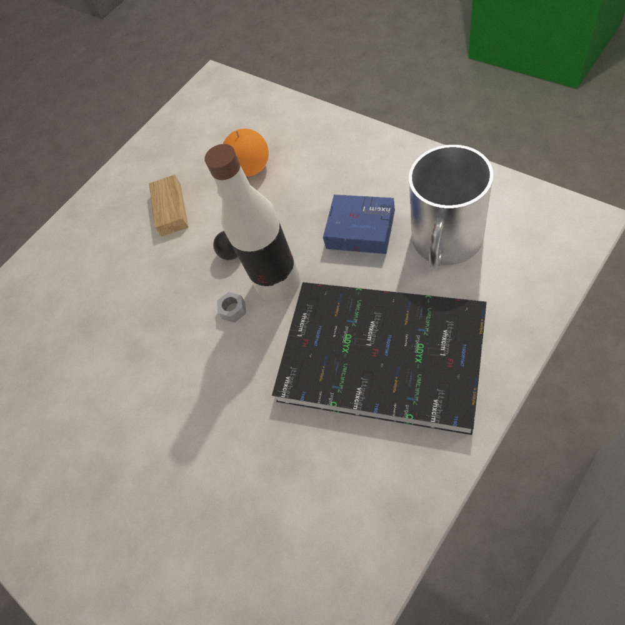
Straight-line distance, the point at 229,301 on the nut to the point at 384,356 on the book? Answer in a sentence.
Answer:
Going straight from the point at 229,301 on the nut to the point at 384,356 on the book covers 21.9 centimetres.
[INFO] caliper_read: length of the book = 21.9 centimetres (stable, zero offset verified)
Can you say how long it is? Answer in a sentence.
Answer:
The true length of the book, not its pixel size, is 21.9 centimetres.
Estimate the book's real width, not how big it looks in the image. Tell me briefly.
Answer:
Width-wise, the book comes in at 15.2 centimetres.
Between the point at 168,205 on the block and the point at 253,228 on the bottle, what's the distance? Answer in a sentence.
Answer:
The Euclidean distance from the point at 168,205 on the block to the point at 253,228 on the bottle measures 26.4 centimetres.
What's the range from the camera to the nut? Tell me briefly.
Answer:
The nut sits 71 centimetres from the camera.
